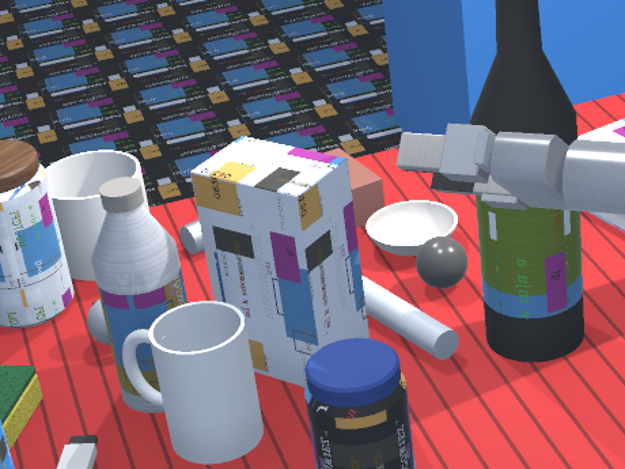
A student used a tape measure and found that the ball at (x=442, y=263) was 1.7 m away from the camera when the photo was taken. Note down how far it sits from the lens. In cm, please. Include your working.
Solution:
Depth ~ 170.0 cm (from the question)
So the depth is 170.0 cm.
